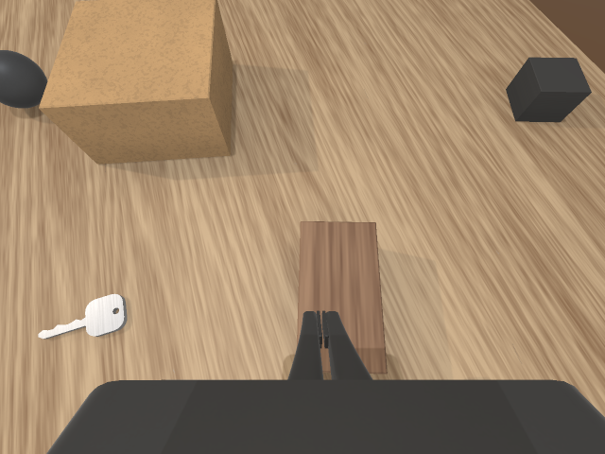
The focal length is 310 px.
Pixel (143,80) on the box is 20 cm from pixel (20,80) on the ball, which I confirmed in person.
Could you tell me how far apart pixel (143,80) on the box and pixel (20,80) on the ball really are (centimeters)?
20cm
